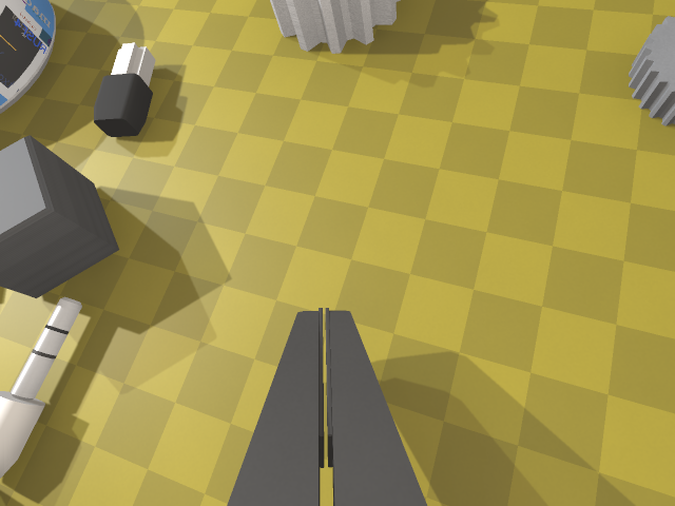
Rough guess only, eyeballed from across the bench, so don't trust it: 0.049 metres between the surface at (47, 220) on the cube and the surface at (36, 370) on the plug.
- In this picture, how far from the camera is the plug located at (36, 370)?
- 0.125 metres
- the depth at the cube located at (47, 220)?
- 0.119 metres
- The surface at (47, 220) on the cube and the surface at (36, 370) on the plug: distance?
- 0.043 metres
